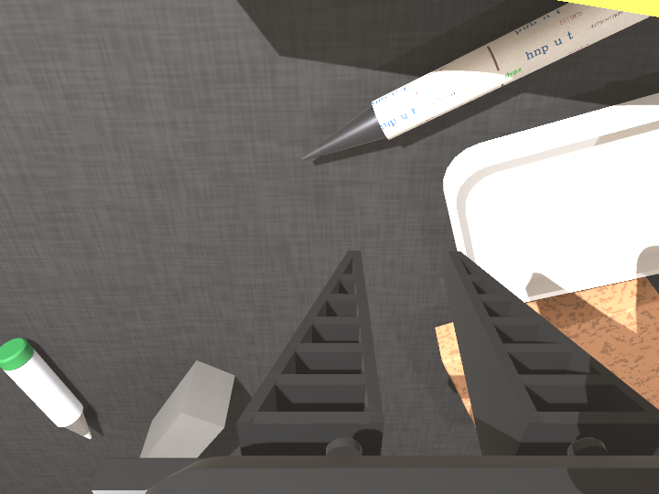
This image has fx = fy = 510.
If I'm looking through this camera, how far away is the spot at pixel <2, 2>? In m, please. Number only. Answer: 0.175
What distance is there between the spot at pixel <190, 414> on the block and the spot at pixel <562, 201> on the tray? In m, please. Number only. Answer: 0.208
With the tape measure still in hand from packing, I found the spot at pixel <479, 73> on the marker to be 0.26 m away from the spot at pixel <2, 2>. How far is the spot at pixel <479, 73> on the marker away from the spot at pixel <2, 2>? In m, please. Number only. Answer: 0.26
